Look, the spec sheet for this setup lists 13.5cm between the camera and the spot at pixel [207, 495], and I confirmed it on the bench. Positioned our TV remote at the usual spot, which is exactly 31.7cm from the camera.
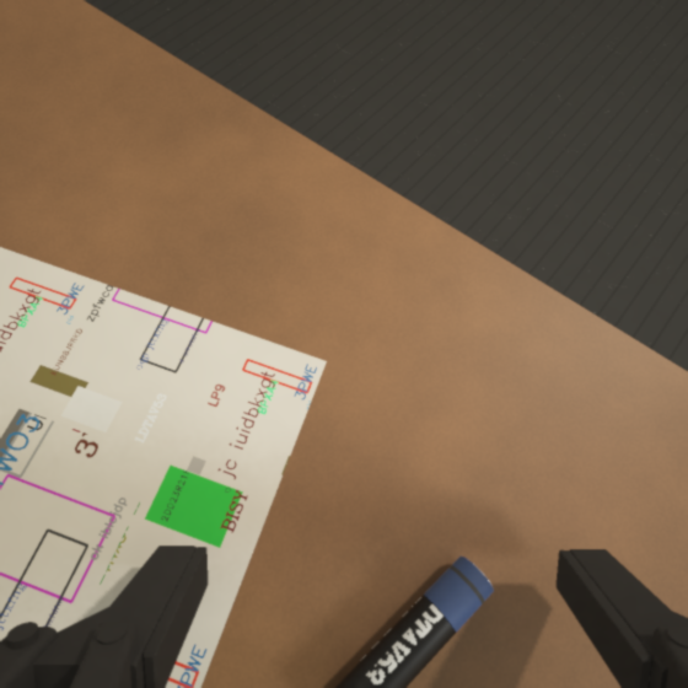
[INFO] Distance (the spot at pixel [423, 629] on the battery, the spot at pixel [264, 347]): 8.7cm.
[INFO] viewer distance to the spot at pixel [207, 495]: 13.5cm.
